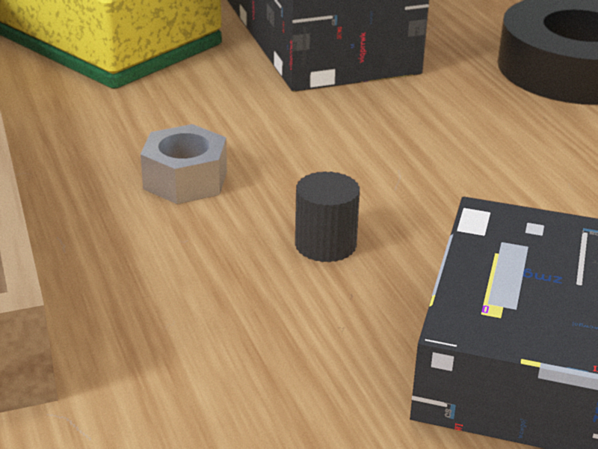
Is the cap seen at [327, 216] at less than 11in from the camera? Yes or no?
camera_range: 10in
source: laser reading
Yes.
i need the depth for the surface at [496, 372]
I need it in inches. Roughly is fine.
8
